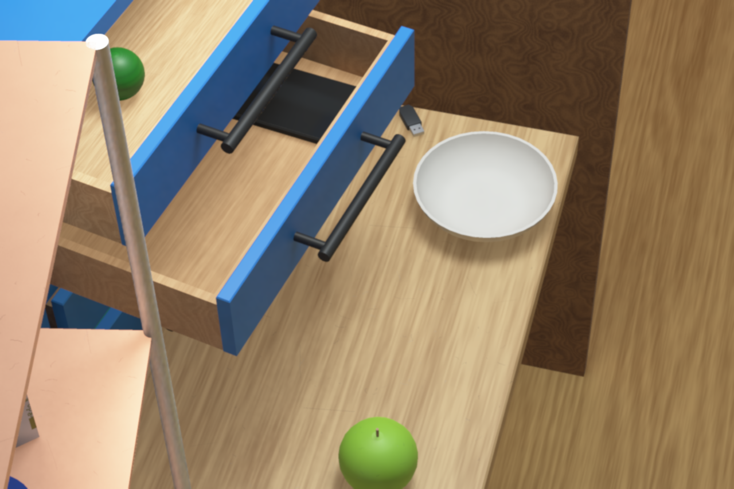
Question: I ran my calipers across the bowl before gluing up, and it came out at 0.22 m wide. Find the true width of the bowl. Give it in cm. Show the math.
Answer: Real size: about 22.0 cm (given)
No estimate is needed, so the answer is 22.0 cm.
